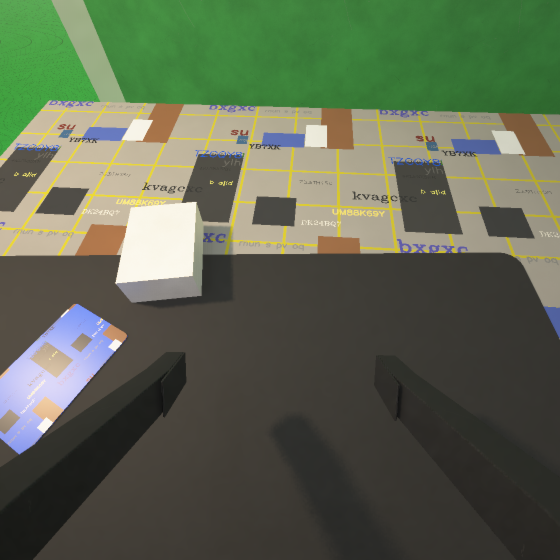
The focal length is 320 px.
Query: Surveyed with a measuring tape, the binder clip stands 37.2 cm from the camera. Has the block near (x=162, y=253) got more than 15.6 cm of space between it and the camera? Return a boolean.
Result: True
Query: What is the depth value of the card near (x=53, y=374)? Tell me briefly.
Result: Approximately 21.1 cm.
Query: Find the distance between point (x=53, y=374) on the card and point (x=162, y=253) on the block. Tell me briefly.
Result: Straight line: 10.5 cm.
